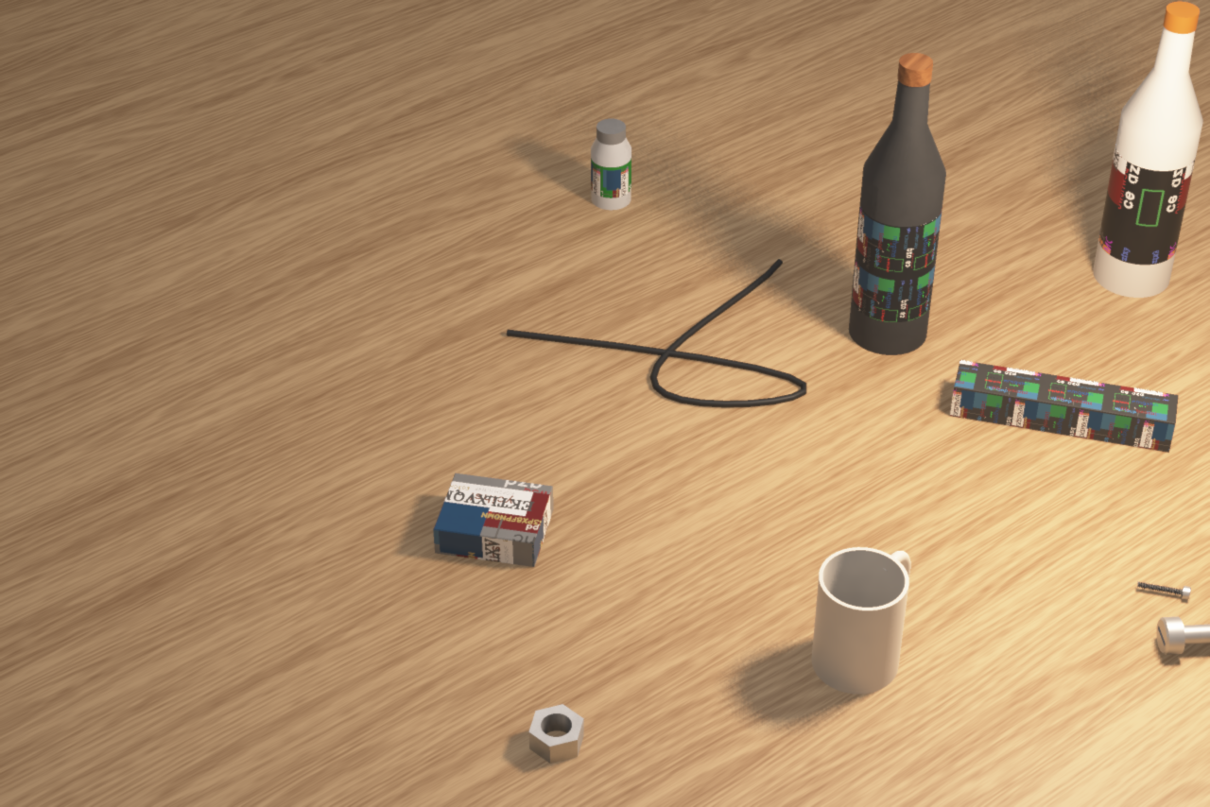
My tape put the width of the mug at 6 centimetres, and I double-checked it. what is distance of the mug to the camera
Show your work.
True size = 6.0 cm (as stated)
Opposite edges: (815, 616), (903, 624)
Size in the image = sqrt((903 - 815)**2 + (624 - 616)**2) = 88 px
Focal length ~ 2110 px
Distance from the camera = focal length * true size / size in the image = 2110 * 6.0 / 88 = 143.9 cm
